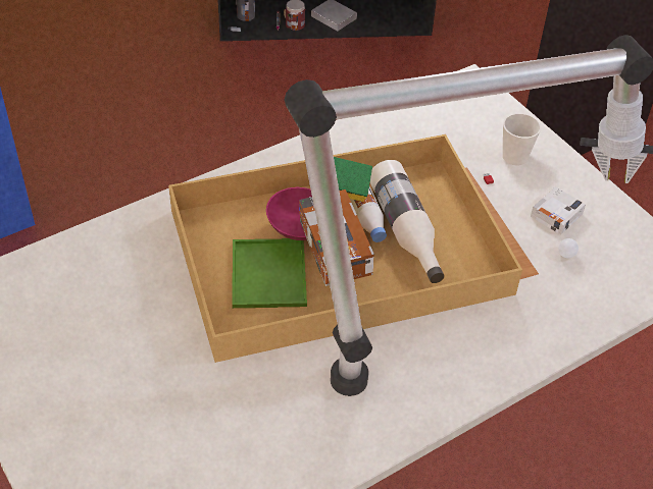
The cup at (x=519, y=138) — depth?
7.3 feet
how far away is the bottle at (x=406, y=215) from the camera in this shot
6.8 feet
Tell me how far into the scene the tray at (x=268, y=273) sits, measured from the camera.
6.8 feet
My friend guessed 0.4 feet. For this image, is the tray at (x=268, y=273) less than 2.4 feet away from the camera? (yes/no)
no
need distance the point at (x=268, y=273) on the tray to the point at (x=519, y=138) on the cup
2 feet
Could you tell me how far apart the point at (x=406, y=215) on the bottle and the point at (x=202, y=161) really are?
5.1 feet
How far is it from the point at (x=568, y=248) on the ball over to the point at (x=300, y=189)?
1.8 feet
